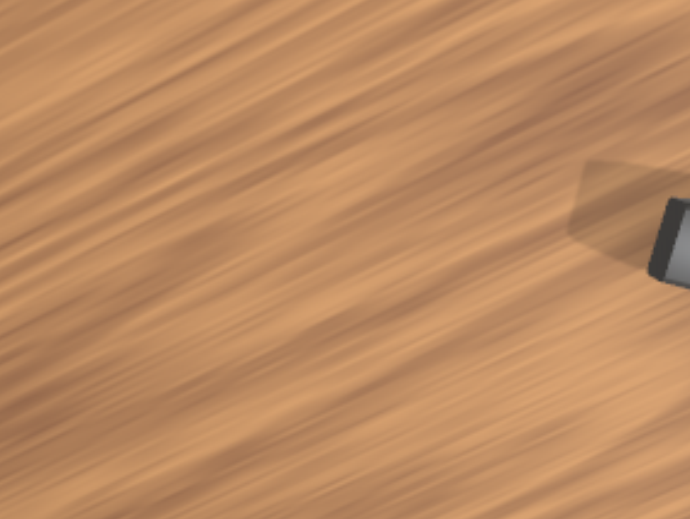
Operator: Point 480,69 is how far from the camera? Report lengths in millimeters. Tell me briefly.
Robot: The distance from the camera to point 480,69 is 153 millimeters.
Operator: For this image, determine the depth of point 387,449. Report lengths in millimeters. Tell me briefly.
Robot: The distance from the camera to point 387,449 is 169 millimeters.
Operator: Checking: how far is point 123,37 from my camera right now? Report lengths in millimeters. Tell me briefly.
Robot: Seen from the camera, point 123,37 lies at a depth of 145 millimeters.
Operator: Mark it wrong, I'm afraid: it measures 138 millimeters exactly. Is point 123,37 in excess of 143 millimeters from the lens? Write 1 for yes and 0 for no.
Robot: 0
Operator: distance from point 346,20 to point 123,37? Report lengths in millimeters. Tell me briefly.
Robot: Measured point to point, point 346,20 and point 123,37 are 34 millimeters apart.
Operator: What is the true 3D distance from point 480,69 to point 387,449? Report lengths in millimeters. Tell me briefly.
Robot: The 3D distance between point 480,69 and point 387,449 comes to 65 millimeters.
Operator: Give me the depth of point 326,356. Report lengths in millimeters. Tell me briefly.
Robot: The camera sees point 326,356 at a depth of 155 millimeters.
